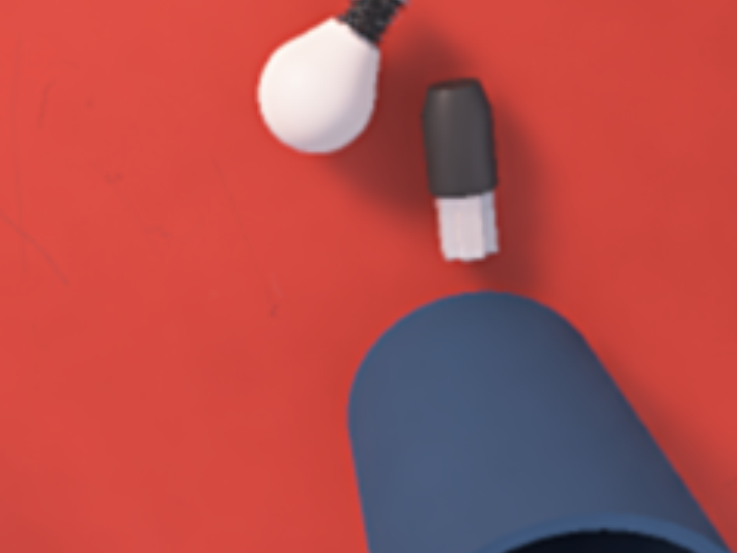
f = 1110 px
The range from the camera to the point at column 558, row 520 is 0.18m.
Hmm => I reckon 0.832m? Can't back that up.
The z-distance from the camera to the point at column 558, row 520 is 0.18m.
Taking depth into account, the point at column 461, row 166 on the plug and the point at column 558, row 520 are 0.092m apart.
